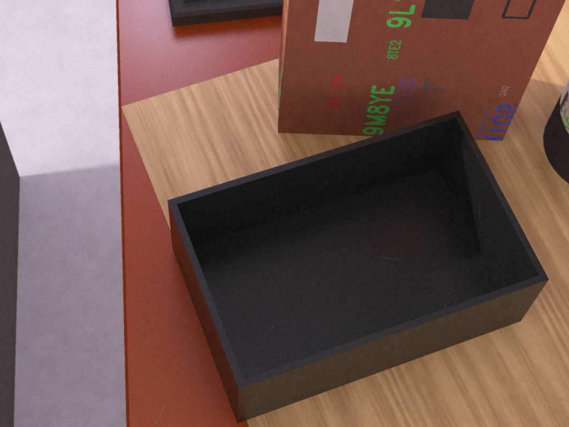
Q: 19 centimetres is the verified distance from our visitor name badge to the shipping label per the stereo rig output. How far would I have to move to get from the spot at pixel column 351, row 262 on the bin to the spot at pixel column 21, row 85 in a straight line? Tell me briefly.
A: I'd say 122.5 centimetres.
